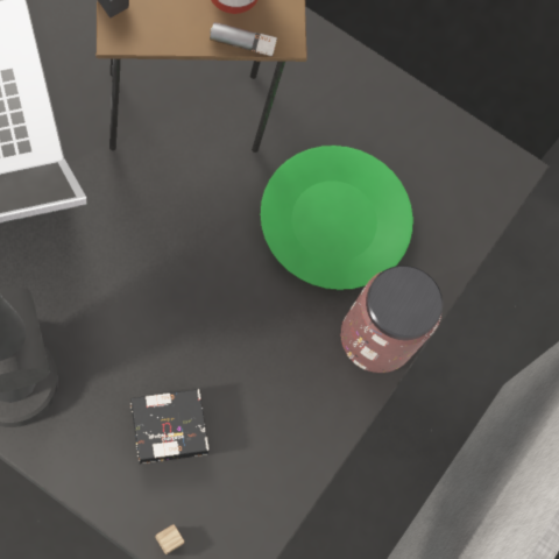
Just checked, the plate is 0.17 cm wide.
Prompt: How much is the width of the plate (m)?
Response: About 0.17 m, going by the photo. Is 0.17 cm a typo?

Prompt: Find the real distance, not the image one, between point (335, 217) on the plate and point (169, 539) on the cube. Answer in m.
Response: 0.43 m.

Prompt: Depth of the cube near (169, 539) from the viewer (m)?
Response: 1.48 m.

